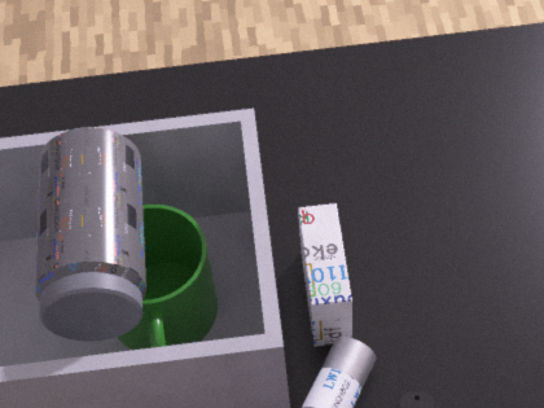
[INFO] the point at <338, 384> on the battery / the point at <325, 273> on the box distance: 7.9 cm
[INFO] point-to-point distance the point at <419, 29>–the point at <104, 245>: 164.3 cm
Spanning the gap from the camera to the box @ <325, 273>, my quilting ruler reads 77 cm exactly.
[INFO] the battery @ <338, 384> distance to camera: 75.4 cm
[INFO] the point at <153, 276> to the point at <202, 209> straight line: 7 cm
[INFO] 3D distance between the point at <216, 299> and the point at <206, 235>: 6.7 cm
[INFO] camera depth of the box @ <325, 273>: 77 cm
